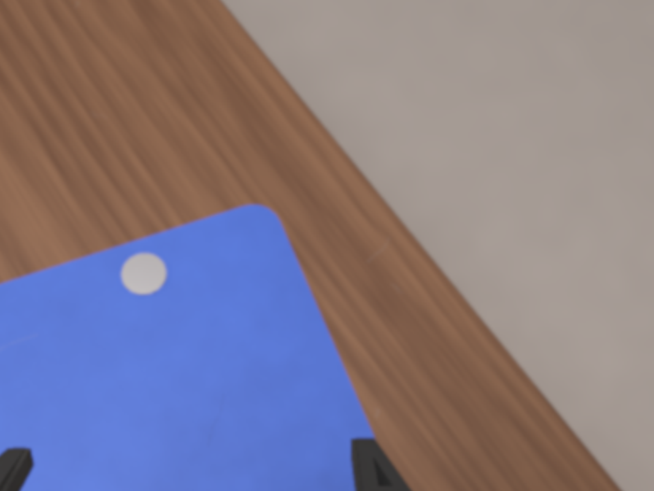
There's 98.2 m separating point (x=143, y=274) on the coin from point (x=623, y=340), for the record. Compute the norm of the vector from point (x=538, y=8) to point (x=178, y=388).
129.7 centimetres
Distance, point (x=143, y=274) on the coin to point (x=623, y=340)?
That 98.2 m doesn't fit this picture. I'd estimate 98.2 centimetres.
